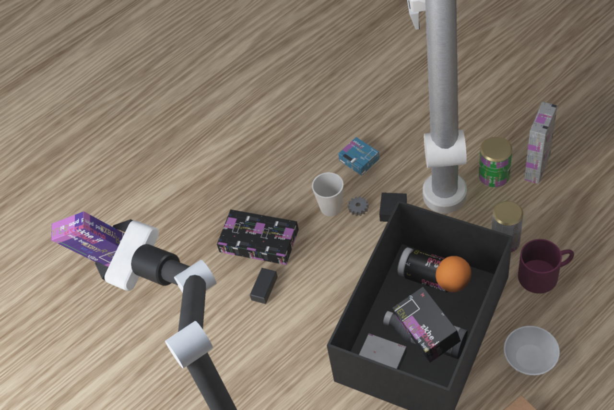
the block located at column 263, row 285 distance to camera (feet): 7
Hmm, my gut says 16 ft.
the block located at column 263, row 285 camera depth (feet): 7
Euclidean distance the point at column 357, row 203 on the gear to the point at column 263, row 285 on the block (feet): 1
